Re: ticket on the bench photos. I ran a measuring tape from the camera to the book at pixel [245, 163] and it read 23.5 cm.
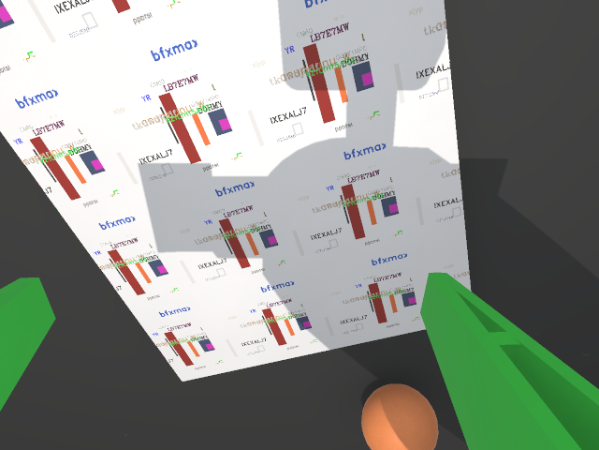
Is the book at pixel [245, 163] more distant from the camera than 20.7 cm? Yes
